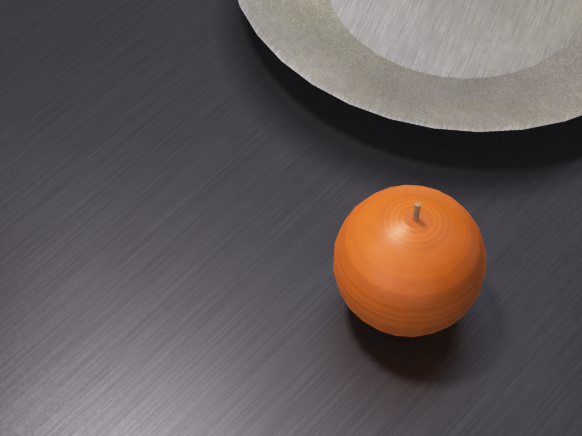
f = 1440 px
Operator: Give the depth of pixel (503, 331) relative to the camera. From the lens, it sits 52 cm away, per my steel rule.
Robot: 52 cm
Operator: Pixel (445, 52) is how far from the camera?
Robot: 60 cm
